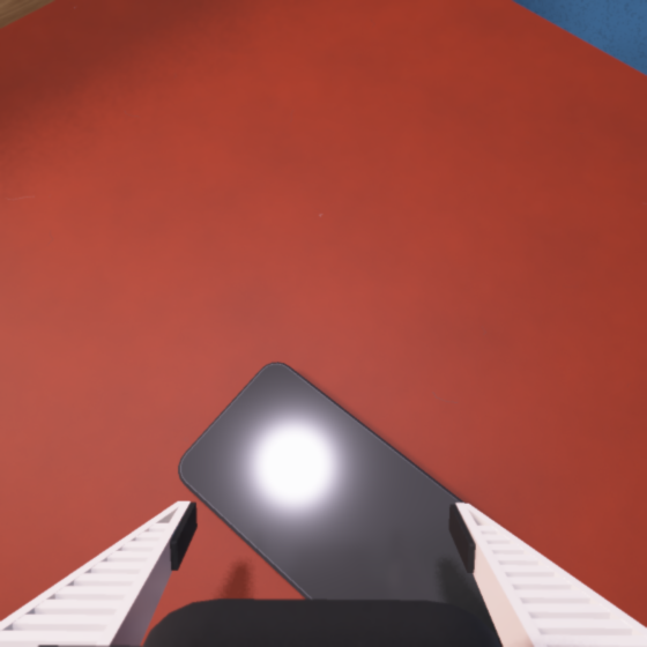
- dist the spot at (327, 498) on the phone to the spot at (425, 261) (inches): 5.6
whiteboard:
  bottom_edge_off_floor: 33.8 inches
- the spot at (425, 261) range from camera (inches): 11.4
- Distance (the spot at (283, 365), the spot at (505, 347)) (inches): 4.6
